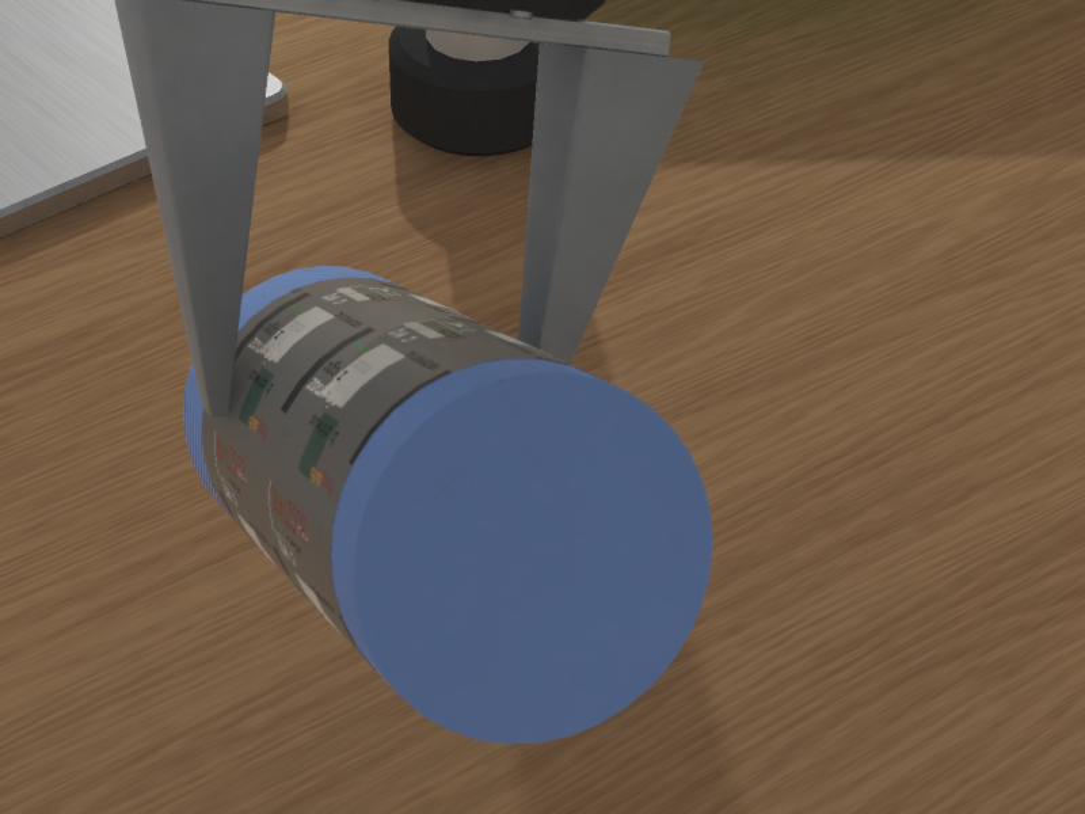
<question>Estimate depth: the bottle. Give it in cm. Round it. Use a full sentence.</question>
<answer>The camera depth at the bottle is 39cm.</answer>
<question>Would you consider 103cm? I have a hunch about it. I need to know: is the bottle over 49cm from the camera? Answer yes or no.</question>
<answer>no</answer>
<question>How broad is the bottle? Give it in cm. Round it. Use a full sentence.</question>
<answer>The width of the bottle is 7cm.</answer>
